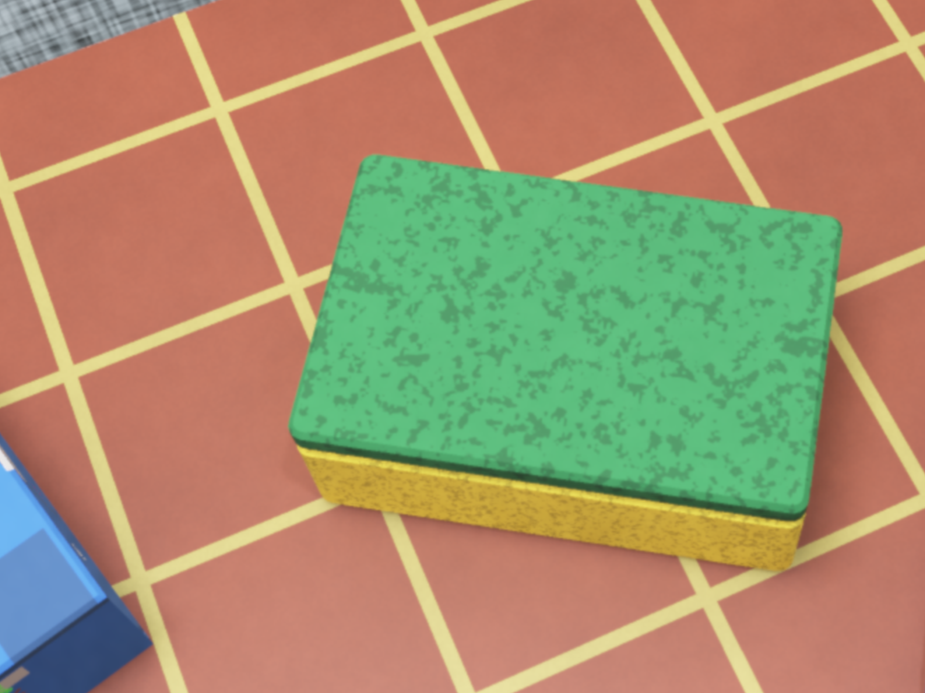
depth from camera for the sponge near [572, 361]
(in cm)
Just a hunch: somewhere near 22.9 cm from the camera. About 26.6 cm
